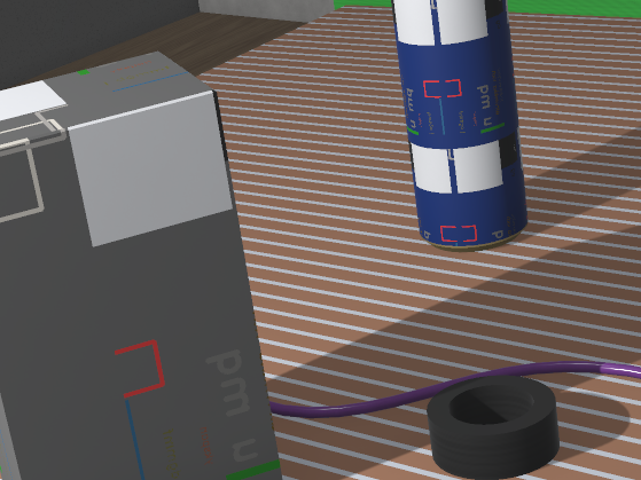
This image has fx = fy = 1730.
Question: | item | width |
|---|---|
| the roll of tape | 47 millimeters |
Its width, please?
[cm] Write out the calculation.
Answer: True size ≈ 4.7 cm (your figure)
So the width is 4.7 cm.
